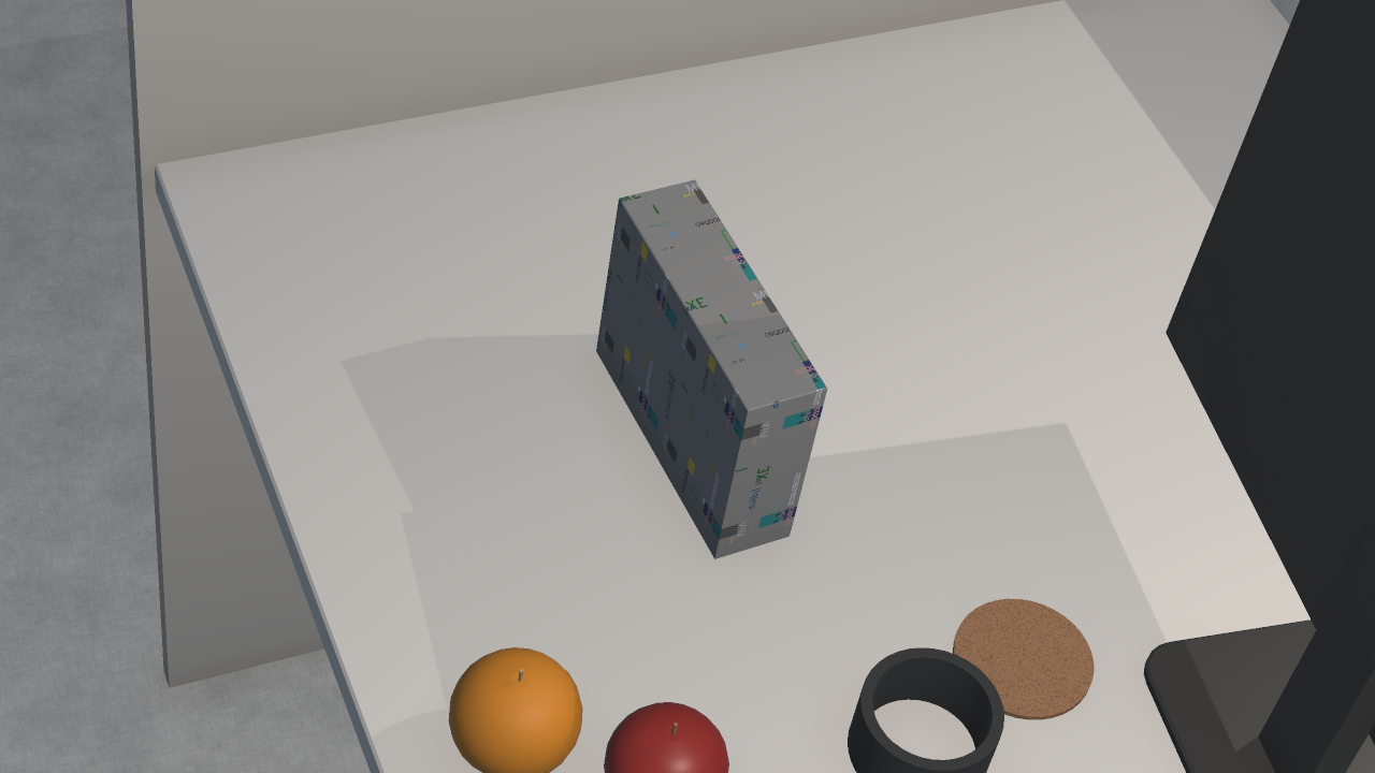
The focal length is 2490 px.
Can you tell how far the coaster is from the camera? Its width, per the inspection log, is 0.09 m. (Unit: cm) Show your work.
True span ≈ 9.0 cm (your figure)
Edges: (984, 603), (1072, 709)
Apparent span = √((1072 − 984)² + (709 − 603)²) = 138 px
Depth = focal length × true span / apparent span = 2490 × 9.0 / 138 = 162.4 cm
